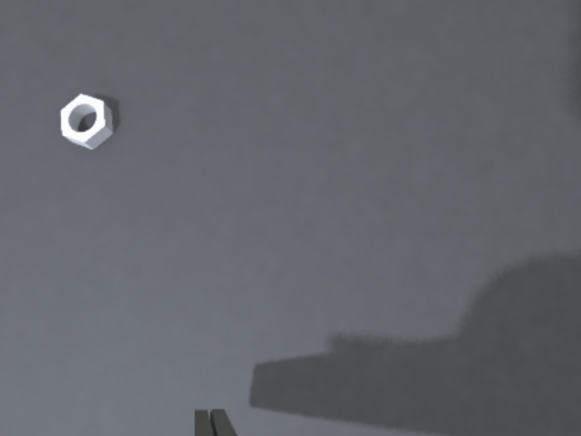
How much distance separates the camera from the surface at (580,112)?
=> 15.2 cm
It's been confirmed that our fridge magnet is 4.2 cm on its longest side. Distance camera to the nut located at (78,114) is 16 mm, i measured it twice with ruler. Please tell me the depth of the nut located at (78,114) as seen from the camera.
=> It looks closer to 16.2 cm, so I'd double-check that 16 mm.
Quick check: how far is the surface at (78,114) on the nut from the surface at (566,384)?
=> 13.5 cm
